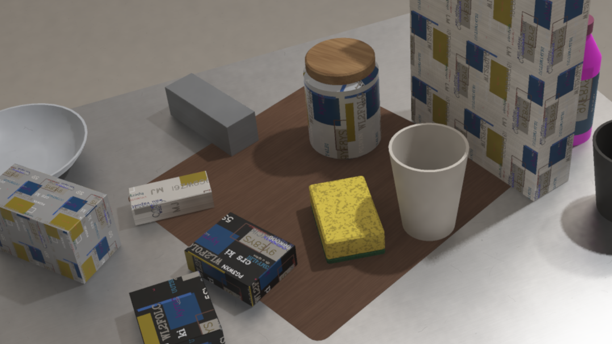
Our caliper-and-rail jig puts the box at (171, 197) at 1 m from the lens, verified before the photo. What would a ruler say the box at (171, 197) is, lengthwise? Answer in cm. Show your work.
Distance from the camera = 100.0 cm (from the question)
Edge pixels: (131, 207), (210, 189)
Apparent span = sqrt((210 - 131)^2 + (207 - 189)^2) = 81 px
Focal length: about 910 px
True span = distance from the camera * apparent span / focal length = 100.0 * 81 / 910 = 8.9 cm
